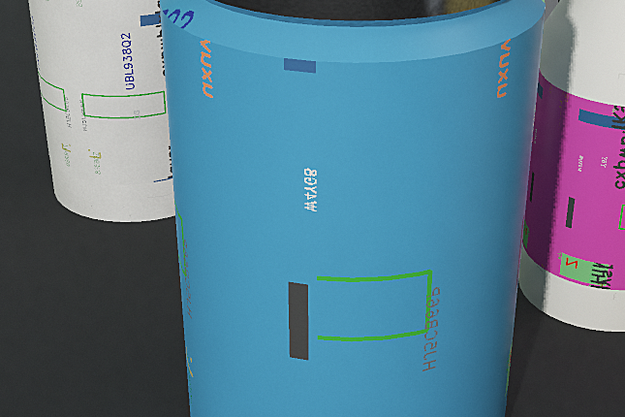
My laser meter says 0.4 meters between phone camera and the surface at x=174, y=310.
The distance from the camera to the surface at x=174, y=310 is 0.4 meters.
